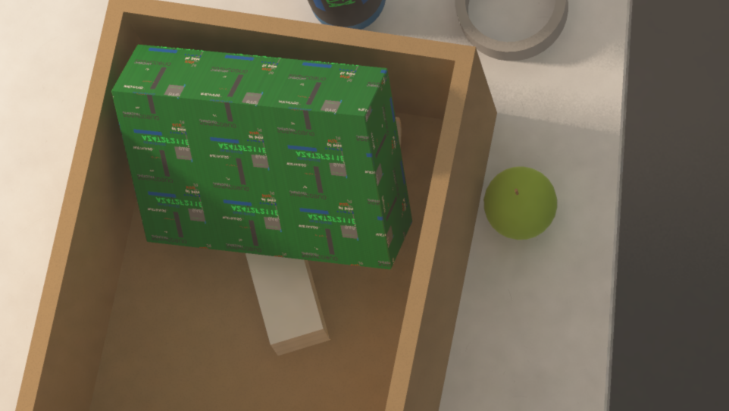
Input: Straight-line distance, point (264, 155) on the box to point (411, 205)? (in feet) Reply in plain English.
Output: 0.6 ft
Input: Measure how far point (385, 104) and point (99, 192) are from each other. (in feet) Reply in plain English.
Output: Looks like 0.8 ft.
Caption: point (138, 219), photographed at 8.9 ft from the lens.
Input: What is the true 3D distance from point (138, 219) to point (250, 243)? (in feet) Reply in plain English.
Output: It comes to 0.4 ft.
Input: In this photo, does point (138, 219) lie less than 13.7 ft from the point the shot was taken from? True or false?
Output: true
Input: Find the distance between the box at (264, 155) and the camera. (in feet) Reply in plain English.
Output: The depth is 8.4 ft.
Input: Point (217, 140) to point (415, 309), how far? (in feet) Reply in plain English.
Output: Straight line: 0.7 ft.
